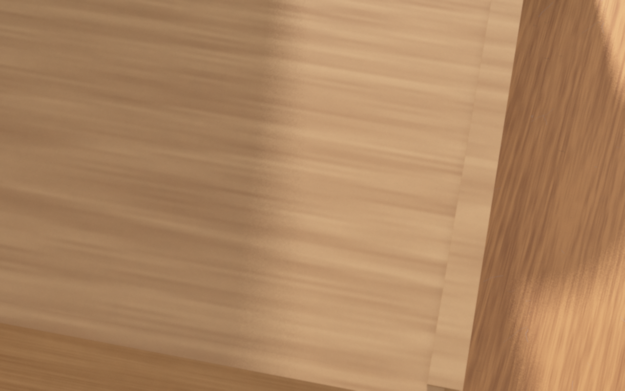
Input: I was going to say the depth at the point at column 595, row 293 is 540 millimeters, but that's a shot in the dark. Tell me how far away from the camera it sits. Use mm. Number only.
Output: 572
